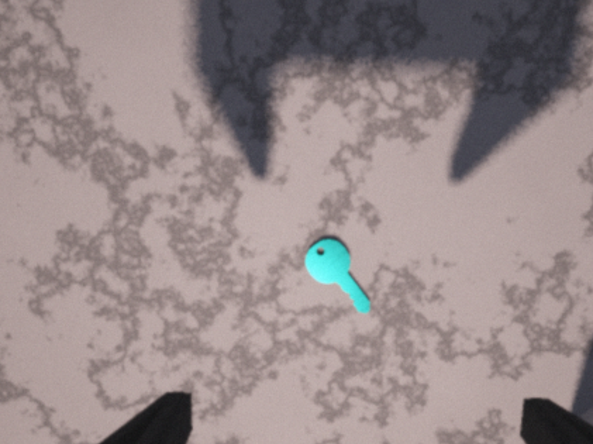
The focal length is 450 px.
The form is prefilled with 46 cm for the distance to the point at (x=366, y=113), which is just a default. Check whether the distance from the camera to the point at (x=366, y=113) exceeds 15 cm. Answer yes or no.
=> Yes.
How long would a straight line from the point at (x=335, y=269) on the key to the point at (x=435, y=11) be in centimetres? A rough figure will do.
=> 12 cm.
